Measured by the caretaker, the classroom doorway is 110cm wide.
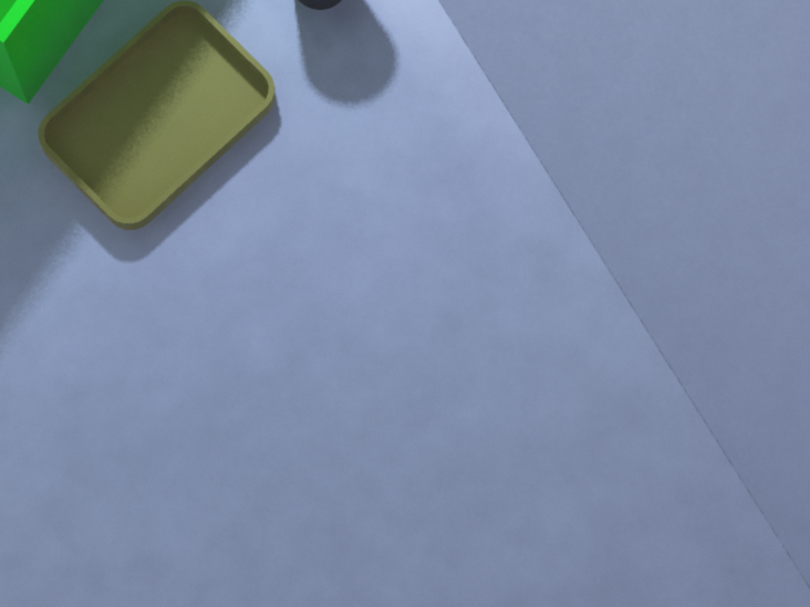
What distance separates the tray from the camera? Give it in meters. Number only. 2.35
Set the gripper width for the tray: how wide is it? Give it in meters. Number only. 0.14
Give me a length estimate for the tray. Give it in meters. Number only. 0.2
